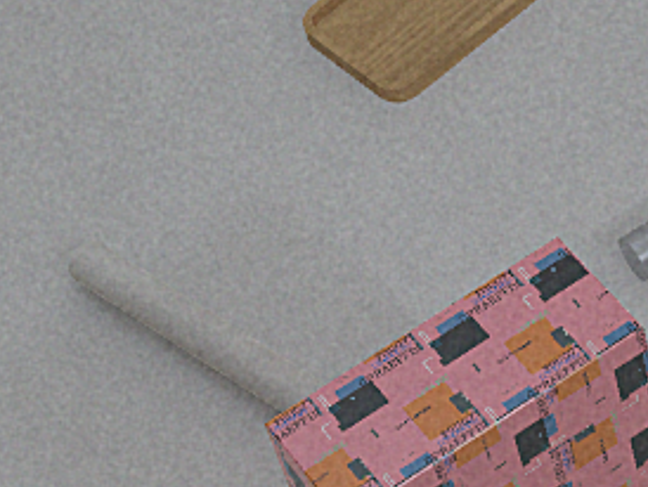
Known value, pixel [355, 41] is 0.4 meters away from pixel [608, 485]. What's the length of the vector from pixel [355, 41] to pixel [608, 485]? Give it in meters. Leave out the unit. 0.4
